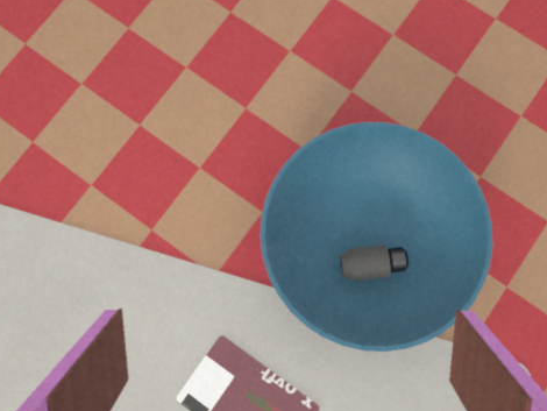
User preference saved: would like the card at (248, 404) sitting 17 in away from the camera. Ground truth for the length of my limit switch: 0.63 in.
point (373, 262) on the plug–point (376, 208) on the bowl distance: 2 in
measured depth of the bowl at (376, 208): 13 in
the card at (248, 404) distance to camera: 13 in
